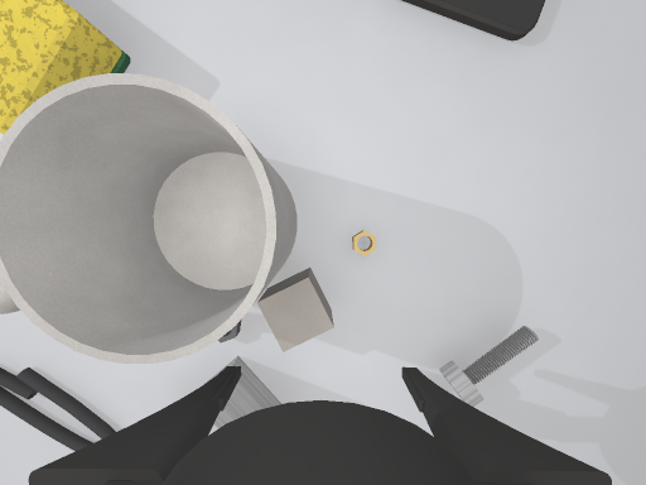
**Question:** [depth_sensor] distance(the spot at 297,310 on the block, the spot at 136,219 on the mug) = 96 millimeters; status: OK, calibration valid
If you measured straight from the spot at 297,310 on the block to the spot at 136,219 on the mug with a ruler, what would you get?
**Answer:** It's 96 millimeters, as stated.

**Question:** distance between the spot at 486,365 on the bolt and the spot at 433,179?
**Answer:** Straight line: 111 millimeters.

